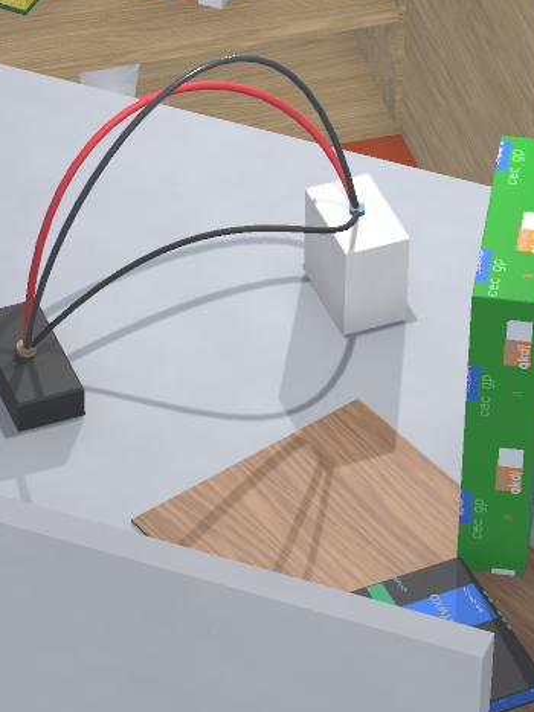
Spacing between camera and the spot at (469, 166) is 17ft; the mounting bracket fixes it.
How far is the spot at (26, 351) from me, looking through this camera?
12.7ft
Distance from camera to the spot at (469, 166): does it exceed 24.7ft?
No
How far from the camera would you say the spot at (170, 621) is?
9ft
